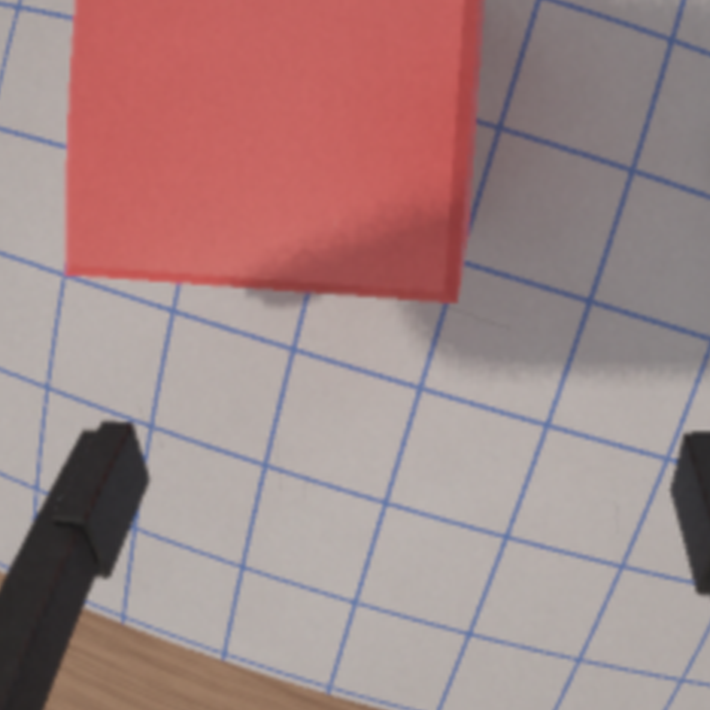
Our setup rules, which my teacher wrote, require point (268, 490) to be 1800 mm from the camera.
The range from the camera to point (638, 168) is 136 mm.
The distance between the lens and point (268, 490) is 165 mm.
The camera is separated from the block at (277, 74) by 78 mm.
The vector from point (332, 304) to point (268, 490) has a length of 42 mm.
